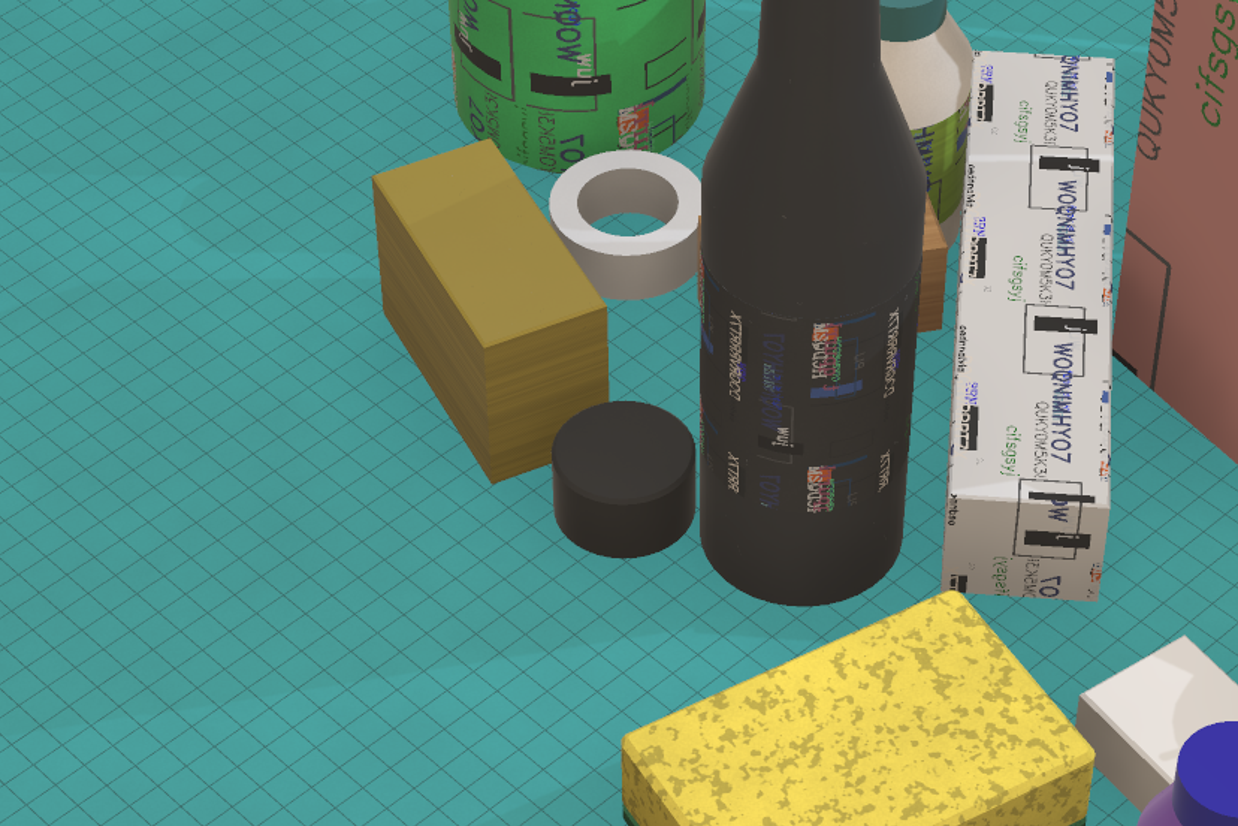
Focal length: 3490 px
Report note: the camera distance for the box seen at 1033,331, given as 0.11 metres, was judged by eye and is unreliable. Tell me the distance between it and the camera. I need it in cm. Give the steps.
Real span ~ 4.6 cm
Opposite edges: (956, 321), (1111, 330)
Span in the image = sqrt((1111 - 956)**2 + (330 - 321)**2) = 155 px
Depth = focal length * real span / span in the image = 3490 * 4.6 / 155 = 103.6 cm
